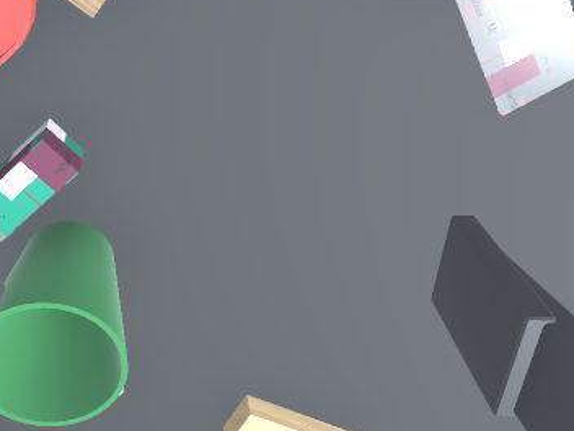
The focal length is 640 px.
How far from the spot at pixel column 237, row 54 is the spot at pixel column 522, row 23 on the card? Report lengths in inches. roughly 6.2 inches
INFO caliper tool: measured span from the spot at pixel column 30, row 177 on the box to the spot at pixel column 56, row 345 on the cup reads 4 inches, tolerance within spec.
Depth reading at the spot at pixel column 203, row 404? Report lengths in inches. roughly 18 inches
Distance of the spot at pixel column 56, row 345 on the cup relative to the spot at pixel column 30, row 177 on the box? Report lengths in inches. 4 inches
